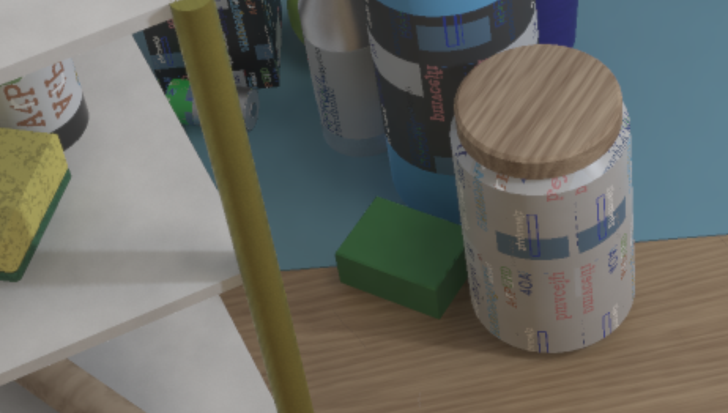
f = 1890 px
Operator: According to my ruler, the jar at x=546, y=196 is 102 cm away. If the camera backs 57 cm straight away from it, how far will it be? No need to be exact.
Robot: 159 cm.
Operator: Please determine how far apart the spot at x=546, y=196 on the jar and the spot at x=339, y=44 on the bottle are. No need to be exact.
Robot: About 22 cm.
